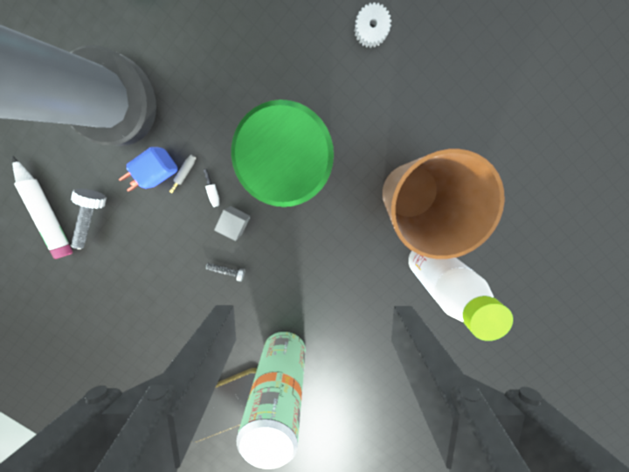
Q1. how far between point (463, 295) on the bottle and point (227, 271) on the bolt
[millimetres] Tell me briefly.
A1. That's roughly 244 mm.

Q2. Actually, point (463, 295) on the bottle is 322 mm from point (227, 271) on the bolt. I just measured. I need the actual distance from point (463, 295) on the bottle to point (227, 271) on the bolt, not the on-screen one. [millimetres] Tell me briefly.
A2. The stated value is 322 mm.

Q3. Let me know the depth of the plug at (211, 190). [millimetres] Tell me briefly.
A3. 413 mm.

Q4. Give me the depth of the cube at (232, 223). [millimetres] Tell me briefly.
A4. 404 mm from the camera.

